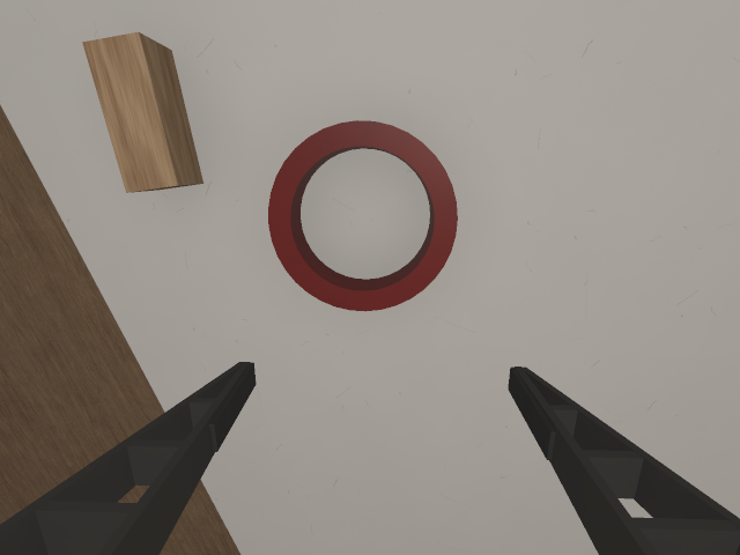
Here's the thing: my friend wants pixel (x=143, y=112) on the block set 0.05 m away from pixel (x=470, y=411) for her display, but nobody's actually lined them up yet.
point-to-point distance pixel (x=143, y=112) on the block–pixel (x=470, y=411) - 0.25 m.
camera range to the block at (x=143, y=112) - 0.19 m.
